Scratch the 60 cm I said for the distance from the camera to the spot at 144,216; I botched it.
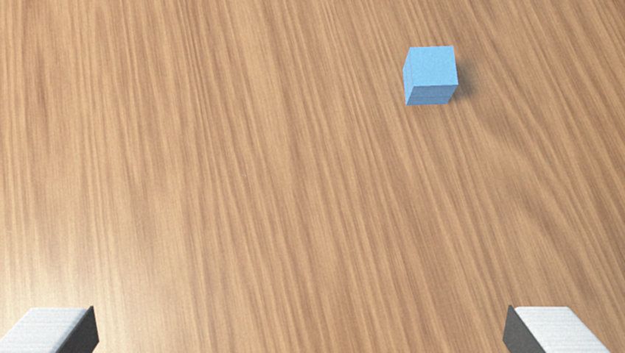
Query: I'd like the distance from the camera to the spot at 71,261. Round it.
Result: 35 cm
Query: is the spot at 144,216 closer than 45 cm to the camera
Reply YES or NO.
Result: YES
